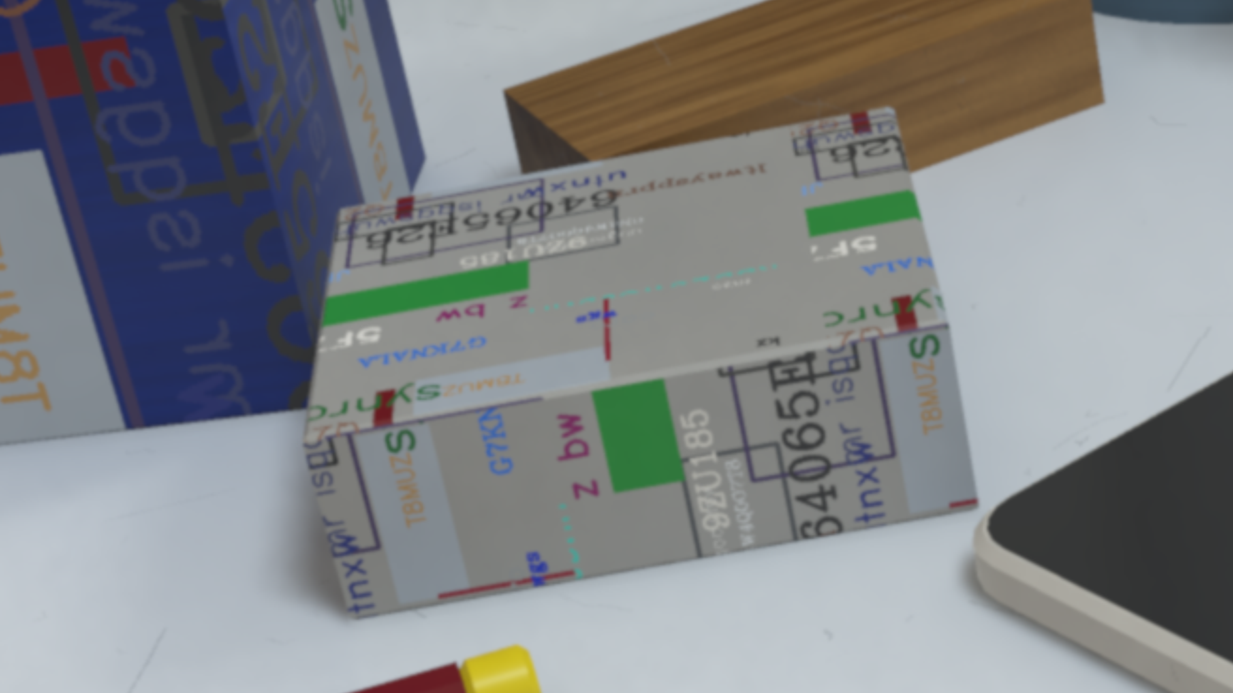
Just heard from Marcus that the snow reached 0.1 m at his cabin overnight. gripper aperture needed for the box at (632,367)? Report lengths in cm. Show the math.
Depth ≈ 39.2 cm
Opposite edges: (306, 422), (944, 306)
Size in the image = √((944 - 306)² + (422 - 306)²) = 648 px
Focal length ≈ 3110 px
Real size = depth · size in the image / focal length = 39.2 · 648 / 3110 = 8.2 cm
